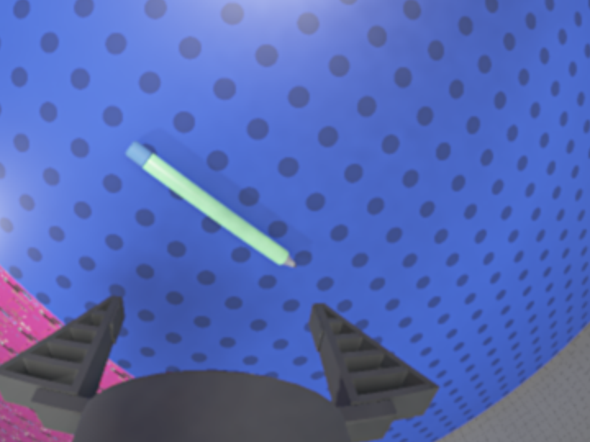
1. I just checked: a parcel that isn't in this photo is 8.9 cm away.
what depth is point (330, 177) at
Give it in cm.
22
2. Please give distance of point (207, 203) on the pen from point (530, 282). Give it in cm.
32.1
